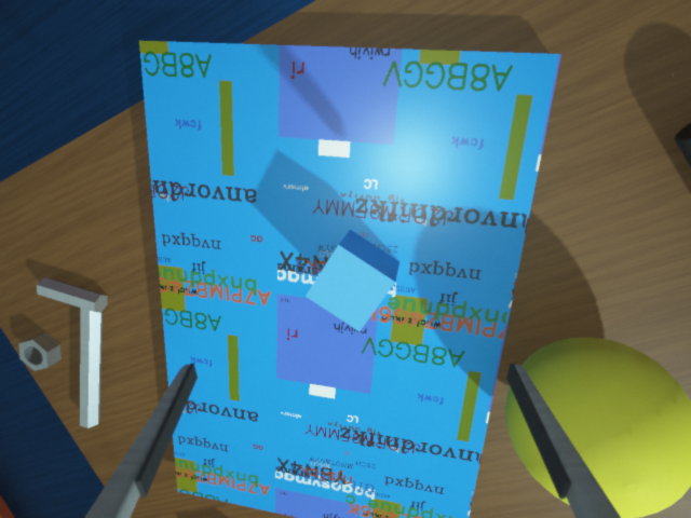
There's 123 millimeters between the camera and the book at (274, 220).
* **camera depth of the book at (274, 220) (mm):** 123
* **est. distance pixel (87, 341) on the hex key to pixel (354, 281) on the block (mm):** 110
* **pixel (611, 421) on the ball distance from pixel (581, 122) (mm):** 73
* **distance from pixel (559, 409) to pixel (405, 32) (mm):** 101
